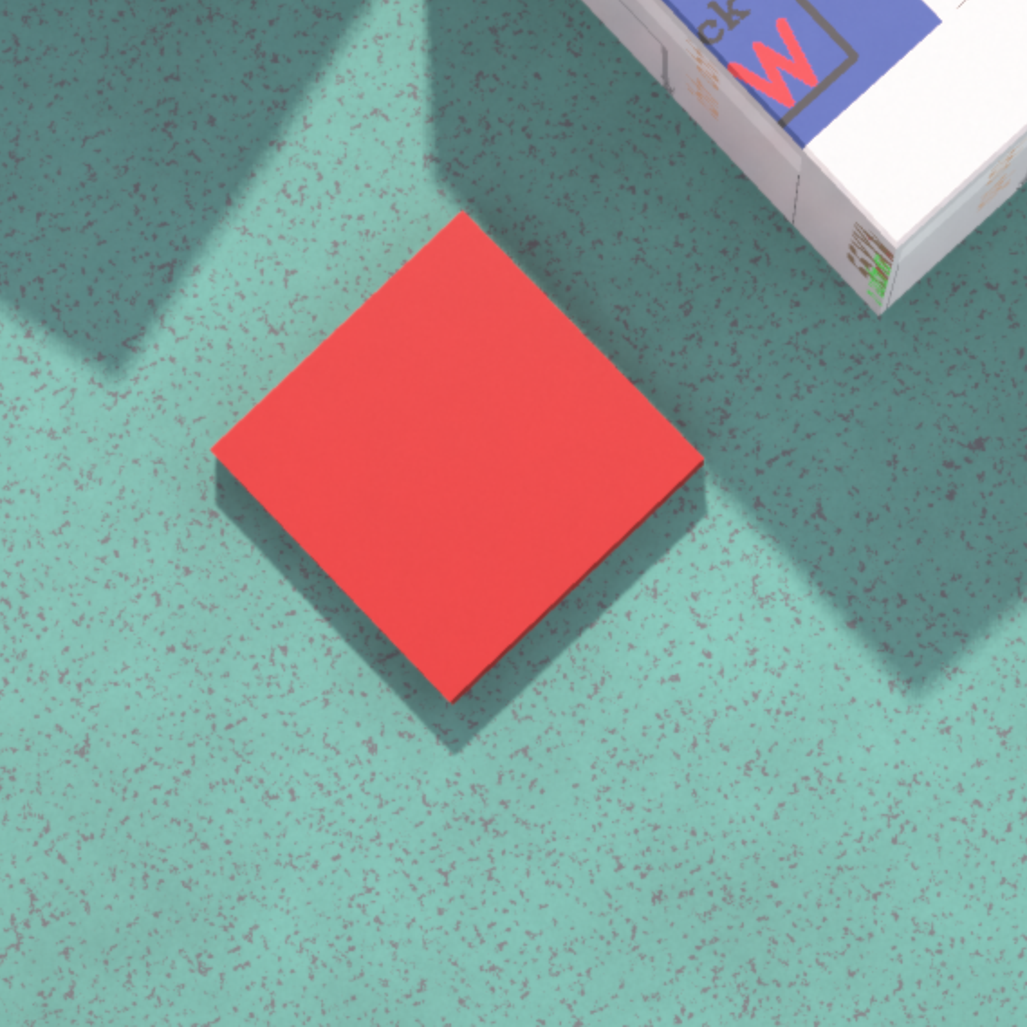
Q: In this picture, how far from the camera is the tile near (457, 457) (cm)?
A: 72.3 cm
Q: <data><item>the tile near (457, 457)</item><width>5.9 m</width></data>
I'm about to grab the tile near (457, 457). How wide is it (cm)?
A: 5.9 m can't be right. It looks like about 5.9 cm.
